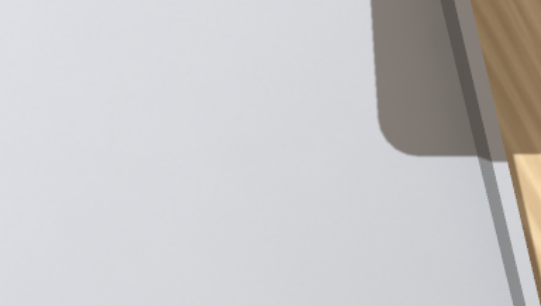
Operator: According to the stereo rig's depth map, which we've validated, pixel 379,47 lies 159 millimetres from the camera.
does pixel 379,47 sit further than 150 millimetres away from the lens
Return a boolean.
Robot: true
